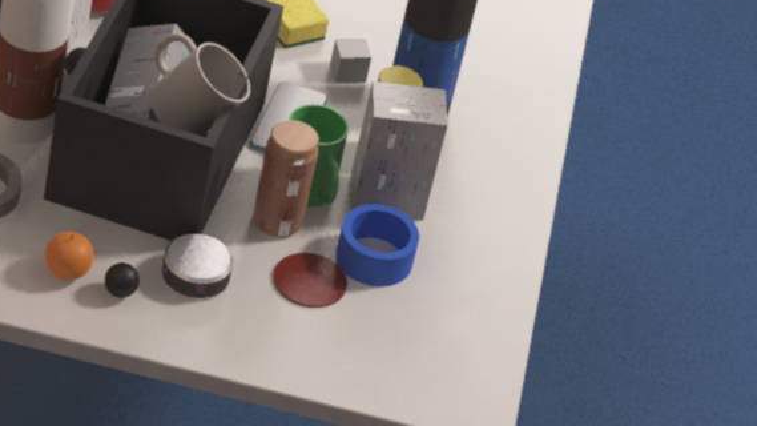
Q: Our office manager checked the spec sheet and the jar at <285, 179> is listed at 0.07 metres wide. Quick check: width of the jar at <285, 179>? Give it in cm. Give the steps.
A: Actual span = 7.0 cm (from the question)
So the width is 7.0 cm.
